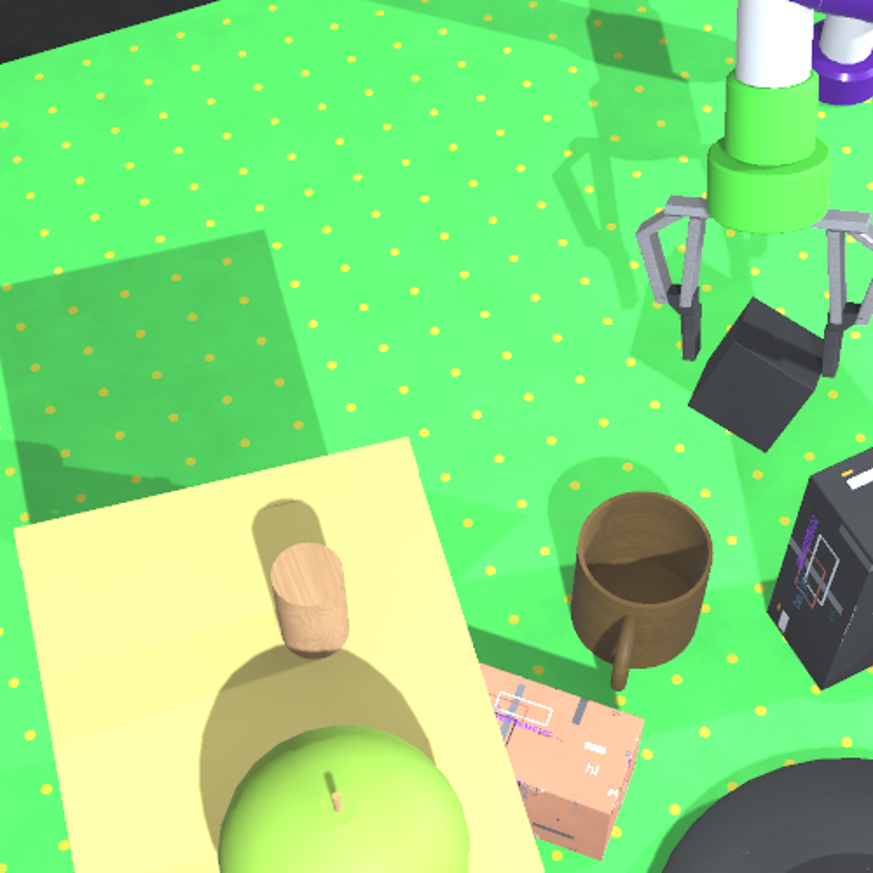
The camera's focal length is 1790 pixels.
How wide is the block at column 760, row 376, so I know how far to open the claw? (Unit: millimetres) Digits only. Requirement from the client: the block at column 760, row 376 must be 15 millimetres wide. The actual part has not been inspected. 61
